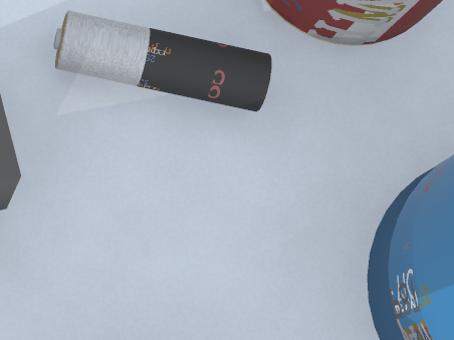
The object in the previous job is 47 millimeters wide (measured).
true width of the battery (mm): 14
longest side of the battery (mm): 51
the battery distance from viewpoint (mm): 336
